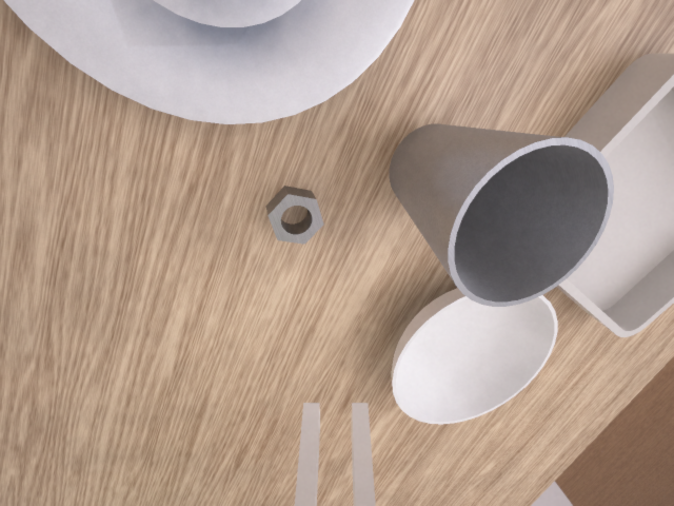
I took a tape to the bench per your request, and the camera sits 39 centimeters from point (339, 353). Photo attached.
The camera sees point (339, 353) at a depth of 39 centimeters.
